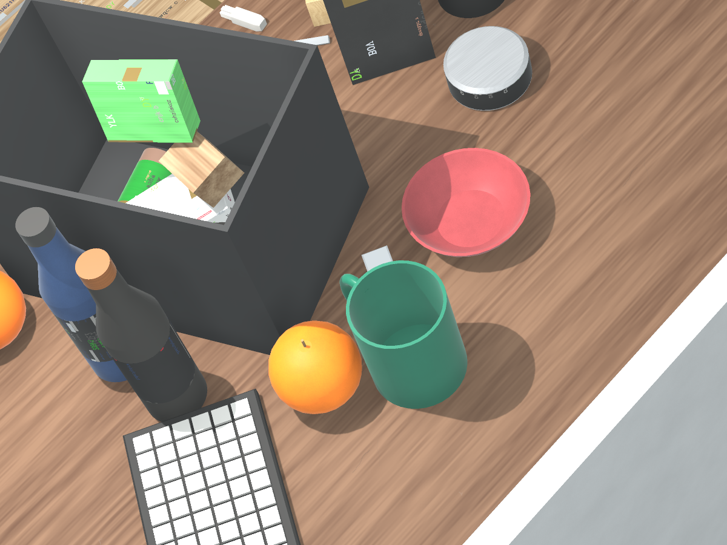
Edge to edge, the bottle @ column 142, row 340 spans 0.06 metres.
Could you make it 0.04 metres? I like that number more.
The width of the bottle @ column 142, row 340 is 0.06 metres.
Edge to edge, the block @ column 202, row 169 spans 0.04 metres.
